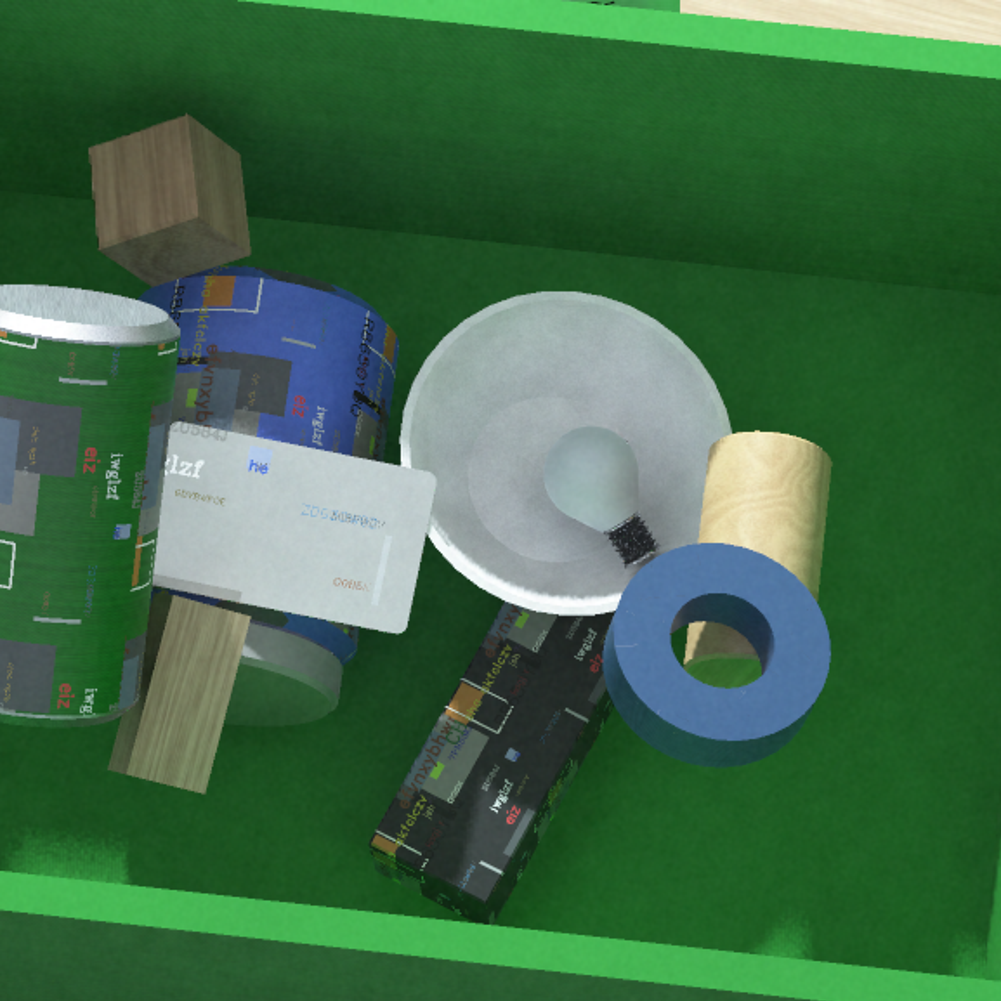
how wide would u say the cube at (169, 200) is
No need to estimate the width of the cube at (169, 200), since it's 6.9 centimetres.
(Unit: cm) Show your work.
Real size = 6.9 cm (as stated)
No estimate is needed, so the answer is 6.9 cm.
